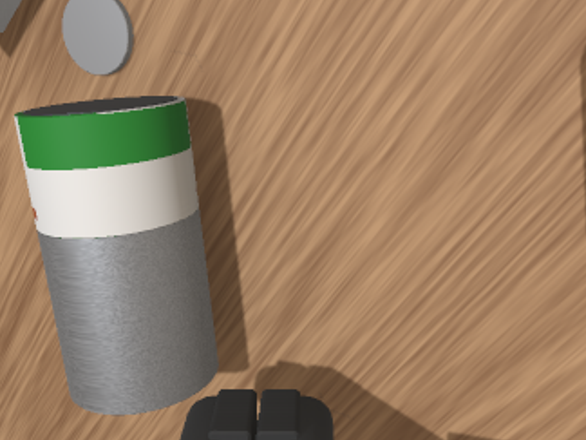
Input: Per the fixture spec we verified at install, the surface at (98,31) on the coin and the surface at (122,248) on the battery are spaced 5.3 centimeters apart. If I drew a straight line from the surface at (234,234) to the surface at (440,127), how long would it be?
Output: 5.3 centimeters
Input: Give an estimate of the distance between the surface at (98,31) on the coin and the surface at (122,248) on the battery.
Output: 5.3 centimeters
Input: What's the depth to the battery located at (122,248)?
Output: 12.3 centimeters
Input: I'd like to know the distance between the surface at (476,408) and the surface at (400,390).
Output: 1.6 centimeters
